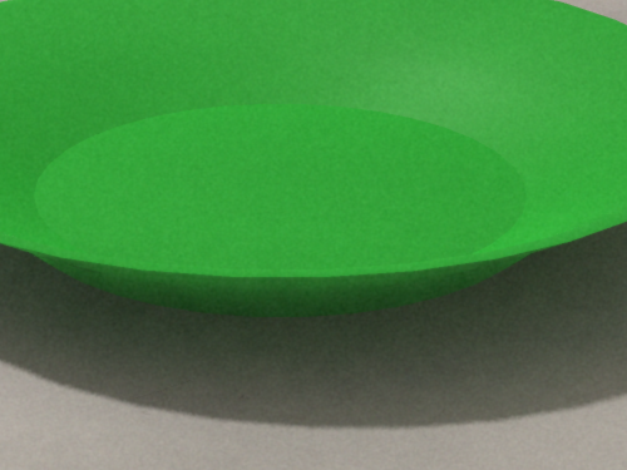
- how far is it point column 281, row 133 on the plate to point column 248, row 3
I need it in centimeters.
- 4.4 centimetres.
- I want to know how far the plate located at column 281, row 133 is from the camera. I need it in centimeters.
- 51.5 centimetres.
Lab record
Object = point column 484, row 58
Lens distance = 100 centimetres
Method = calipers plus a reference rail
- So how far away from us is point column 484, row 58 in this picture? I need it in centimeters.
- 100 centimetres.
